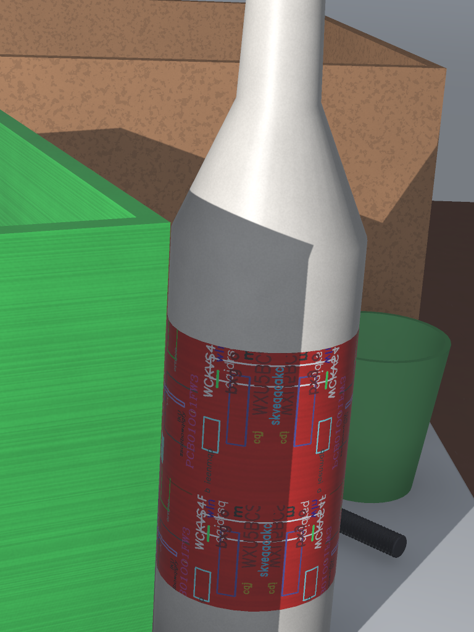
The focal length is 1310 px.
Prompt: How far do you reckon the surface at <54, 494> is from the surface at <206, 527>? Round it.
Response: 0.13 meters

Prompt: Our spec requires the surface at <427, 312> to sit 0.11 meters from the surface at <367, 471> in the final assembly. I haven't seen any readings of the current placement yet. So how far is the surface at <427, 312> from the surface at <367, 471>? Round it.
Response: 3.31 meters

